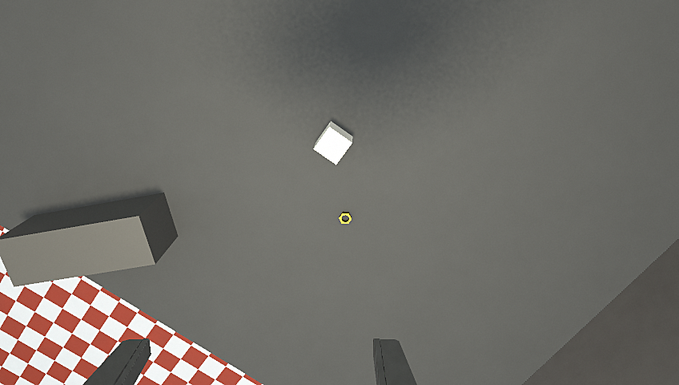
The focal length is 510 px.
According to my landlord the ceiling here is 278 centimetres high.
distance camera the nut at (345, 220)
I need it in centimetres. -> 45.5 centimeters
